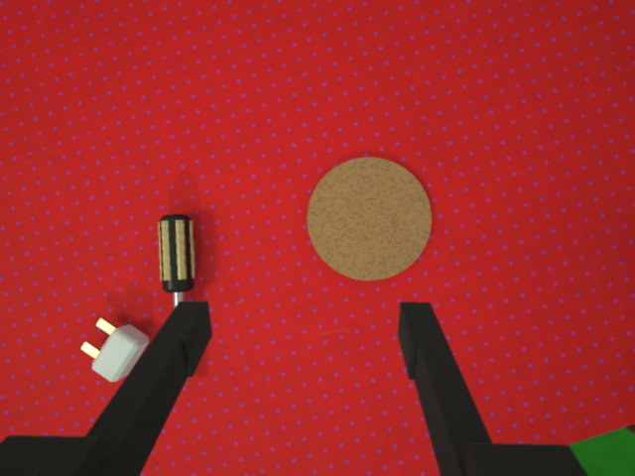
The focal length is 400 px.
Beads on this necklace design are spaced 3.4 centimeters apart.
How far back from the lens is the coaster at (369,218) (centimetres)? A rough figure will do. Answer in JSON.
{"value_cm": 32}

